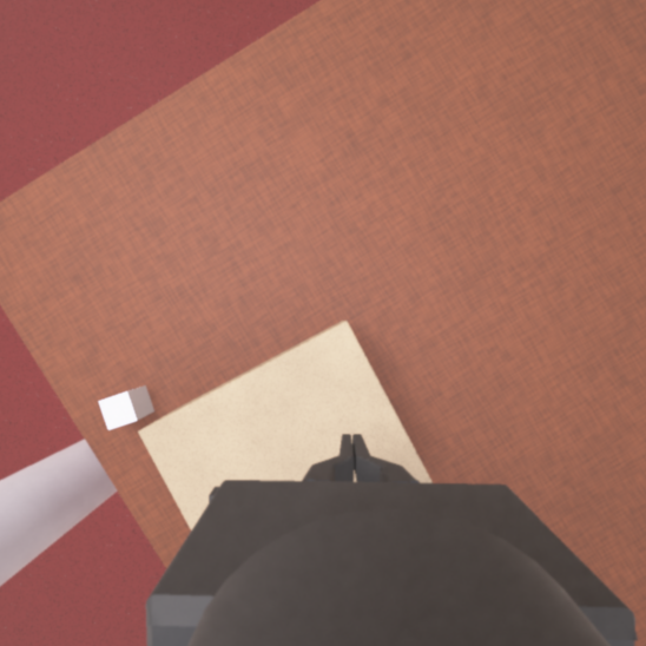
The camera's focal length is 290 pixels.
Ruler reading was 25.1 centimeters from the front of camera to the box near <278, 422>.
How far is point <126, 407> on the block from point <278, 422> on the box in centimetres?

16.6 centimeters

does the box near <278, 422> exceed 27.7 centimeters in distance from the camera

Nope

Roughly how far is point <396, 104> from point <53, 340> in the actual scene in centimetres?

45.9 centimeters

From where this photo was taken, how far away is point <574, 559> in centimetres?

8.2 centimeters

